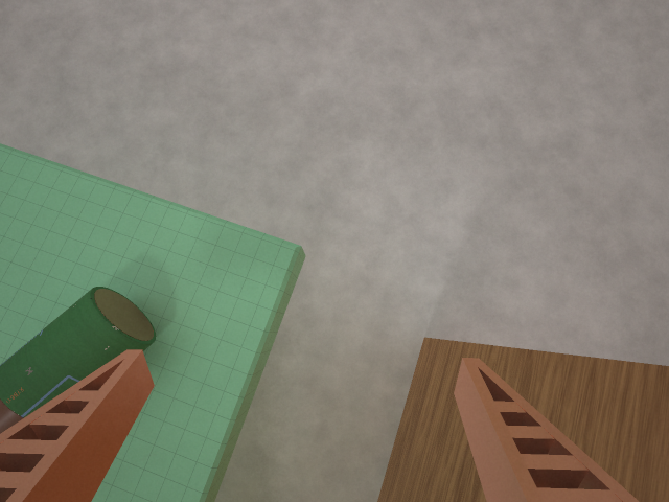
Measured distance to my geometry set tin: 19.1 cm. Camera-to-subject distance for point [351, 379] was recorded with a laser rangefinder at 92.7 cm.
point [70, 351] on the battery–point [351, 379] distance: 83.7 cm
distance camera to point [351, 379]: 92.7 cm
